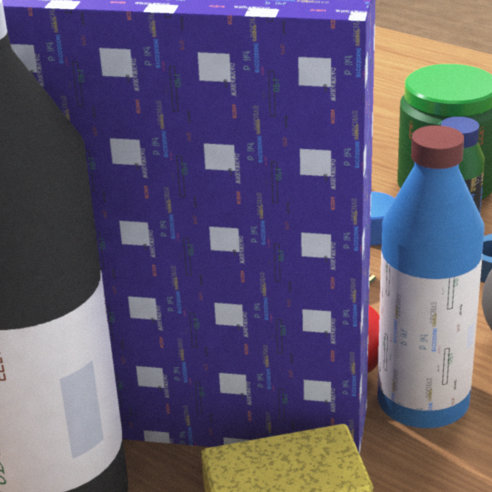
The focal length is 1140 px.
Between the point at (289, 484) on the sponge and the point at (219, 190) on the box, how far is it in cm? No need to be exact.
17 cm

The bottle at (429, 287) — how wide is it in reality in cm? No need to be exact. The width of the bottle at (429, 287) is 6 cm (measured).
6 cm

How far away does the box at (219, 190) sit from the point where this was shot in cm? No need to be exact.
63 cm

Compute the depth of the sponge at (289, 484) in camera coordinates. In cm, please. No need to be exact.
65 cm

